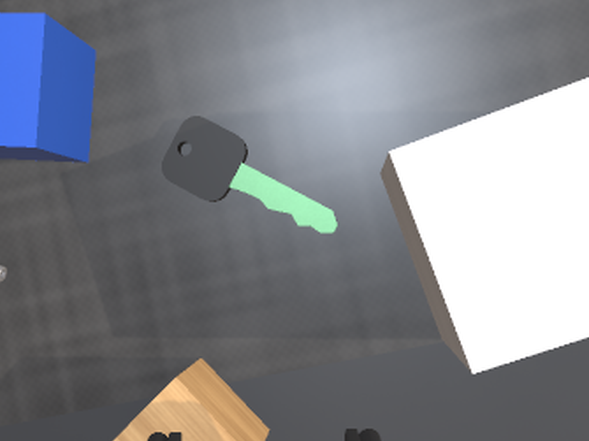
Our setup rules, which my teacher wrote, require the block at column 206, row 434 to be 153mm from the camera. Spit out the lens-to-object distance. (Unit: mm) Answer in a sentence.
Seen from the camera, the block at column 206, row 434 lies at a depth of 160mm.
